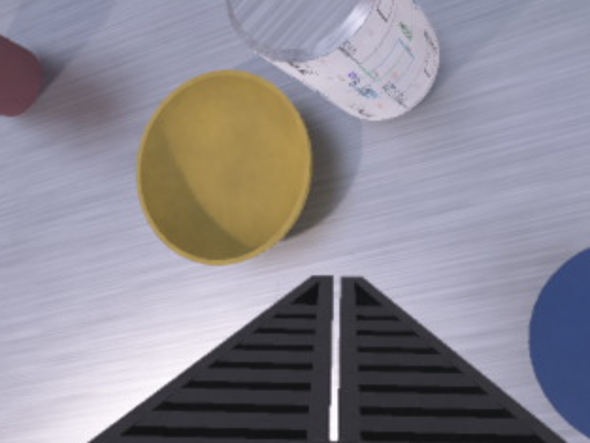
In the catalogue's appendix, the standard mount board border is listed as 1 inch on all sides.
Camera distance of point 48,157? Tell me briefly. Point 48,157 sits 17.9 inches from the camera.
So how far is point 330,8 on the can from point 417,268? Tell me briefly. Point 330,8 on the can and point 417,268 are 6.2 inches apart.
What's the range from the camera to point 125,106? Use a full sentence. Relative to the camera, point 125,106 sits at a depth of 17 inches.
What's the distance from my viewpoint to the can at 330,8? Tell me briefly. The camera depth at the can at 330,8 is 9.7 inches.
